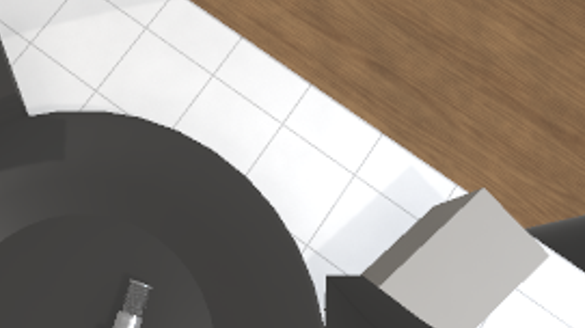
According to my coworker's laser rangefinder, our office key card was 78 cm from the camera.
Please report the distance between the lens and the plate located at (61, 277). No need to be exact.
38 cm

